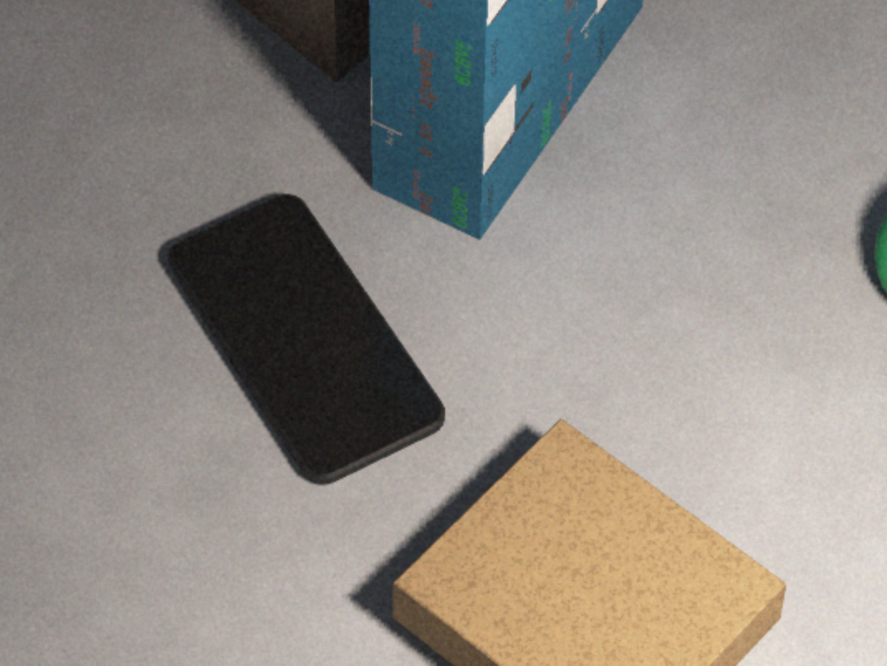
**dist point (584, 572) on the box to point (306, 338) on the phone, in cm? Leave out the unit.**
19

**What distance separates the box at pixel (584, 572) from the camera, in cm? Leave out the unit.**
152

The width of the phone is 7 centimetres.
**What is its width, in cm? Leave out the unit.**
7

